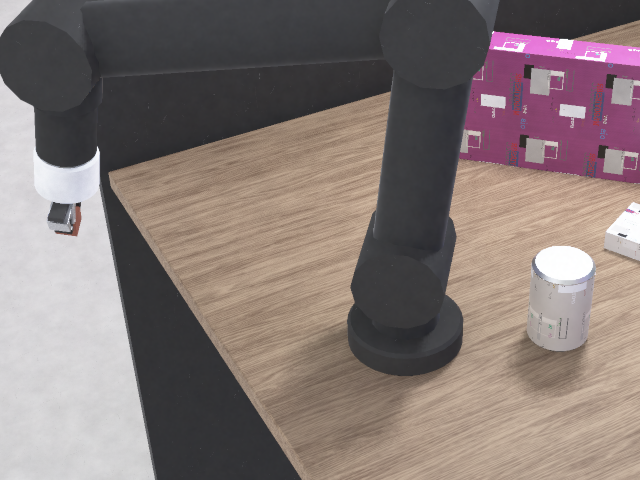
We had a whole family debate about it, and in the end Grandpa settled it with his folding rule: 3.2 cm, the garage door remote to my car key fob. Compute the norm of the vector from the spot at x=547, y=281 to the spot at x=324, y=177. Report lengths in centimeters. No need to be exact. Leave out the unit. 49
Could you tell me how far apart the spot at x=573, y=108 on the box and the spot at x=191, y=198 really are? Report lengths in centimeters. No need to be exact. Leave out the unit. 56
